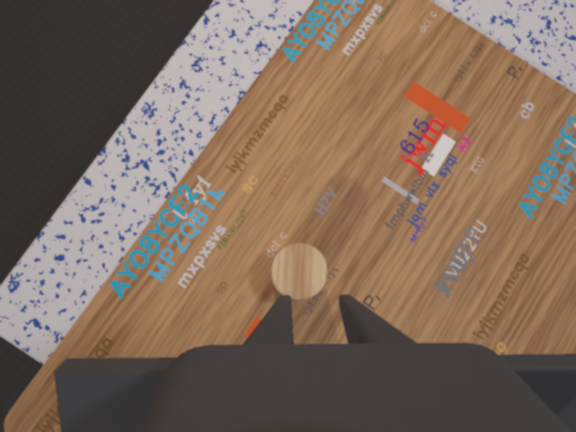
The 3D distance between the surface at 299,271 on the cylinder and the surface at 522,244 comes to 19.2 centimetres.
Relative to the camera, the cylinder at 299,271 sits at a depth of 31.7 centimetres.
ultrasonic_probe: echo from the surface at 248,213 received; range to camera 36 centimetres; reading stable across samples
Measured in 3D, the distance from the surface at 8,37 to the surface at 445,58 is 107.4 centimetres.
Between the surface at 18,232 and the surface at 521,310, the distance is 100.2 centimetres.
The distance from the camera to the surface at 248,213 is 36 centimetres.
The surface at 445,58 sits 39.1 centimetres from the camera.
